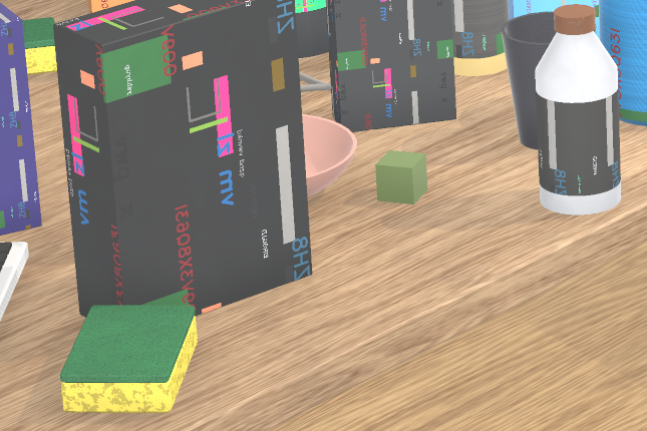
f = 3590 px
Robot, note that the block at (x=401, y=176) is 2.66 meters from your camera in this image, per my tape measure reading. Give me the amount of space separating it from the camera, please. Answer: 2.66 meters
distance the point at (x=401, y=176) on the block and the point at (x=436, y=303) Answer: 0.19 meters
